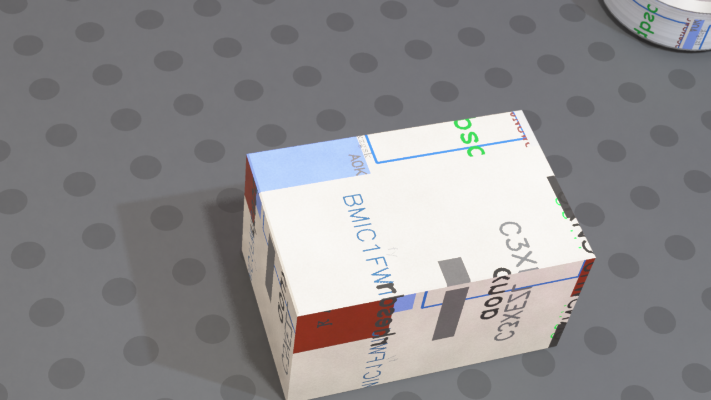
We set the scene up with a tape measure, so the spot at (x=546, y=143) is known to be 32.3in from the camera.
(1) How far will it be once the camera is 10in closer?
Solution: 22.3in.
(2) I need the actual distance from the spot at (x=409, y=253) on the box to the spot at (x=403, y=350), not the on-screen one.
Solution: ~2.5in.
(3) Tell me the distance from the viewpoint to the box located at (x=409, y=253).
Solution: ~25in.
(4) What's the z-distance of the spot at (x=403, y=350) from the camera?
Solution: ~26.2in.
